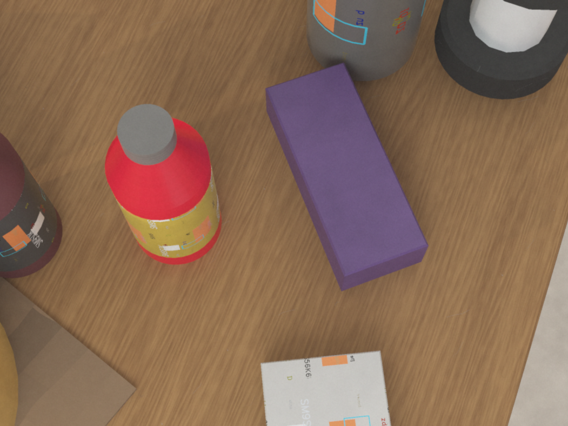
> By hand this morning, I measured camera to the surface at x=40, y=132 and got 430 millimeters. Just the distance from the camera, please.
It's 430 millimeters.
